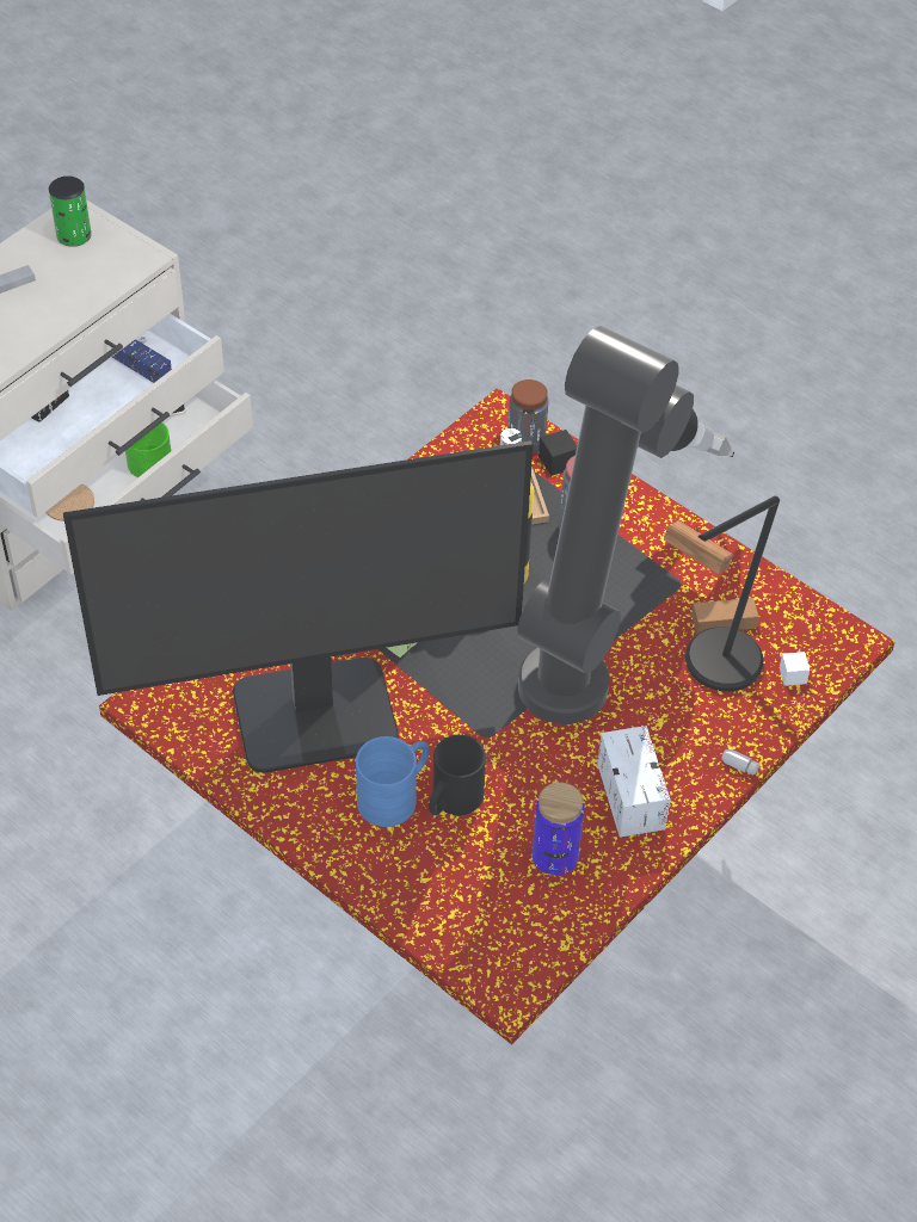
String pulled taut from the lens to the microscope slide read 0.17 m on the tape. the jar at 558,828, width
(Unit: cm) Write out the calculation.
Distance from the camera ≈ 280.0 cm
Edges: (535, 826), (580, 830)
Span in the image = sqrt((580 - 535)^2 + (830 - 826)^2) = 45 px
Focal length ≈ 2100 px
Physical span = distance from the camera * span in the image / focal length = 280.0 * 45 / 2100 = 6.0 cm
